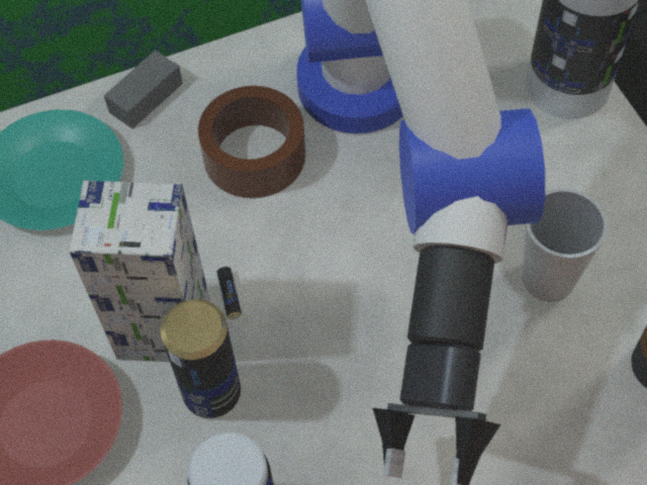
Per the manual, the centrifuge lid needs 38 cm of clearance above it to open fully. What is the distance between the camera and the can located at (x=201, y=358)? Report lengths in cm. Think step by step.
Physical size ≈ 5.1 cm
Opposite edges: (172, 366), (232, 351)
Apparent size = √((232 − 172)² + (366 − 351)²) = 62 px
Focal length ≈ 1100 px
Depth = focal length × physical size / apparent size = 1100 × 5.1 / 62 = 90.5 cm
